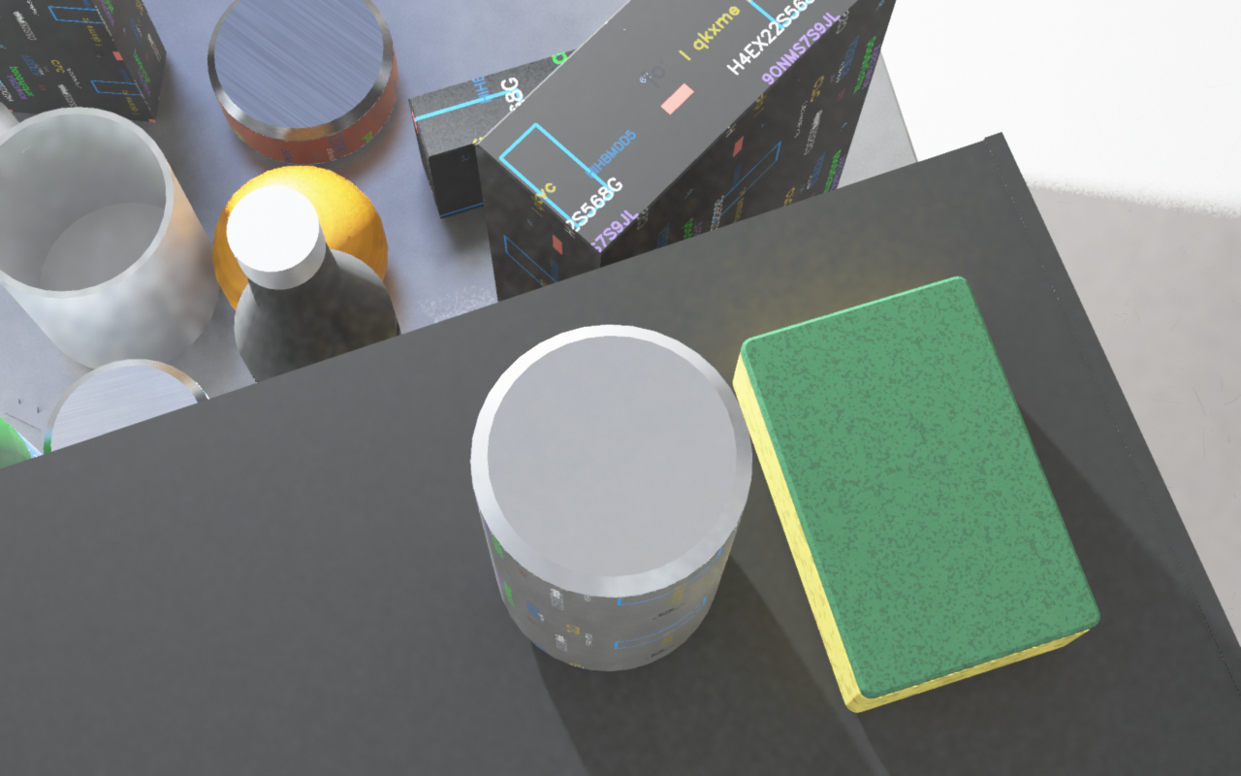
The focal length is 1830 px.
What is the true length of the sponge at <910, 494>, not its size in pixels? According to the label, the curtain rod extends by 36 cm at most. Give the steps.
Distance from the camera ~ 51.5 cm
Edge pixels: (849, 308), (977, 673)
Apparent size = sqrt((977 - 849)**2 + (673 - 308)**2) = 387 px
Real size = distance from the camera * apparent size / focal length = 51.5 * 387 / 1830 = 10.9 cm
